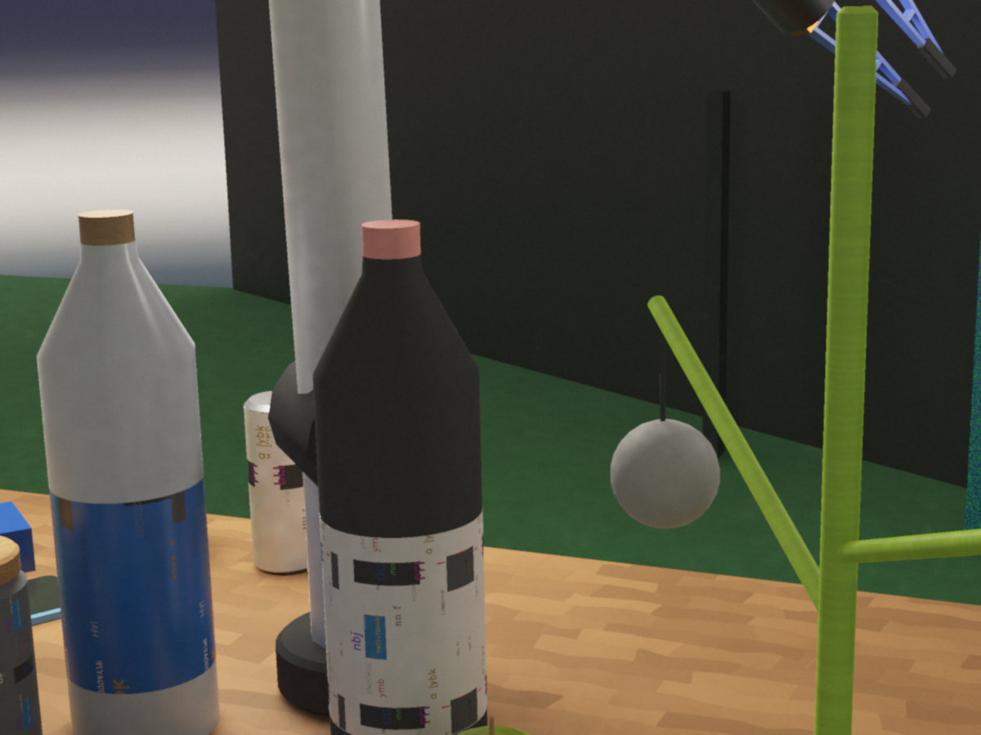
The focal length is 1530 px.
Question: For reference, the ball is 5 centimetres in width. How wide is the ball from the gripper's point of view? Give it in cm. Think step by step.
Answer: True span ≈ 5.0 cm (your figure)
Answer: 5.0 cm
